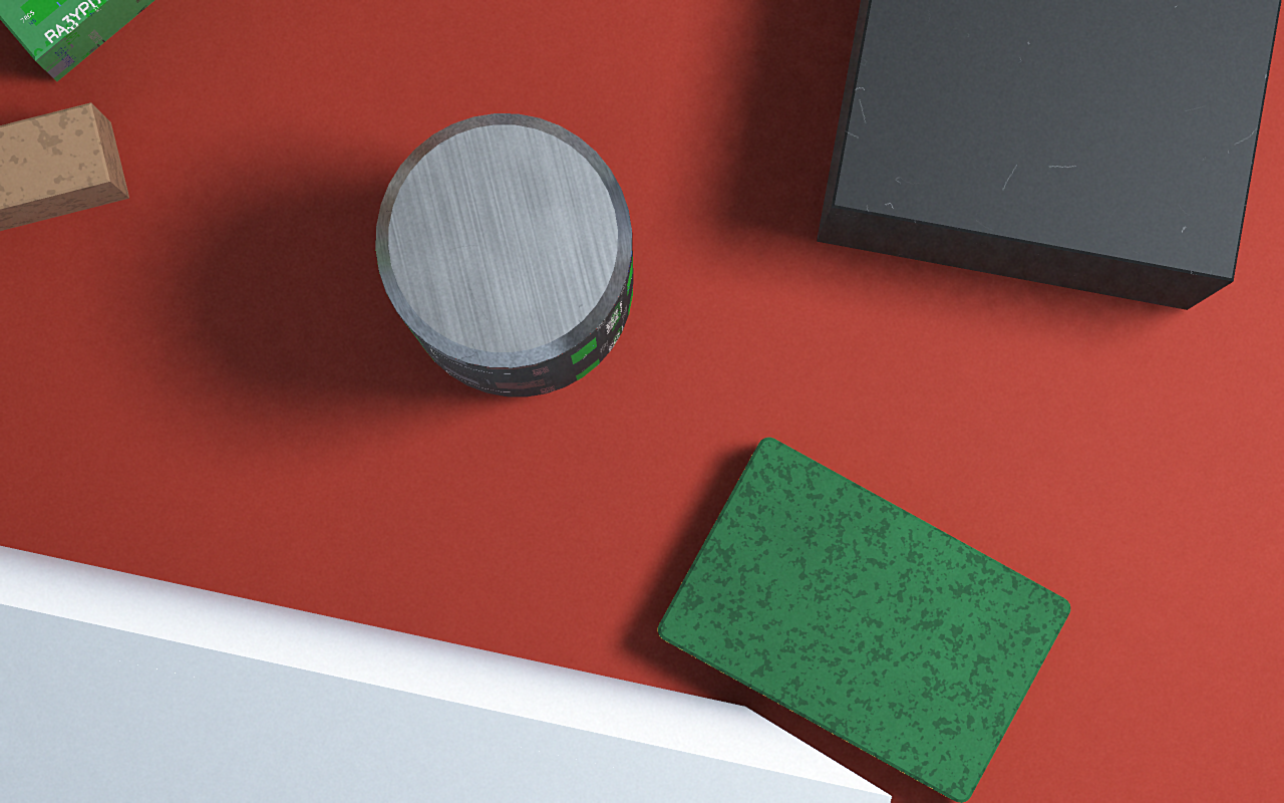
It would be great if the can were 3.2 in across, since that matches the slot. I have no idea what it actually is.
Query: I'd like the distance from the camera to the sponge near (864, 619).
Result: The depth is 36.7 in.
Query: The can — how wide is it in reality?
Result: That'd be about 2.9 in.
